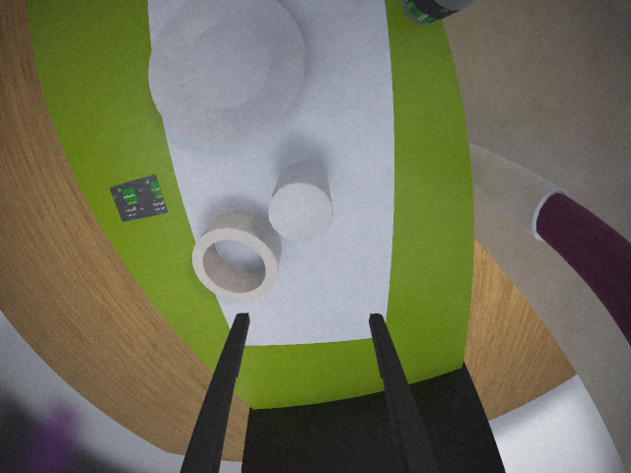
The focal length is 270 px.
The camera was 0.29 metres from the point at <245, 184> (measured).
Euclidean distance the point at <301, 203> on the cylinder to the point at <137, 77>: 0.24 metres
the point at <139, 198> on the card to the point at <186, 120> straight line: 0.13 metres
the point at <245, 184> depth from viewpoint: 0.29 metres
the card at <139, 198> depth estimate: 0.29 metres
